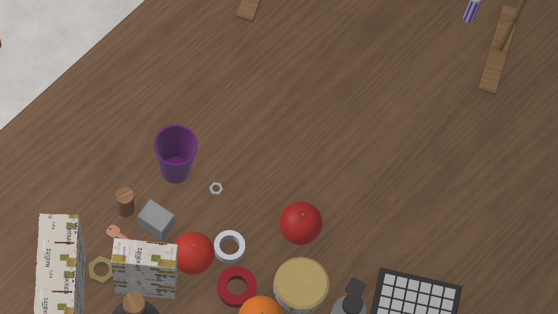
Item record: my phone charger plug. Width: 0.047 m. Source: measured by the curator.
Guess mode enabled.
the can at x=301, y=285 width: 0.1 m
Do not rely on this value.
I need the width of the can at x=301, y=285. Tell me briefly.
0.08 m

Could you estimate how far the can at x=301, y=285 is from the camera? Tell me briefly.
Maybe 2.34 m.

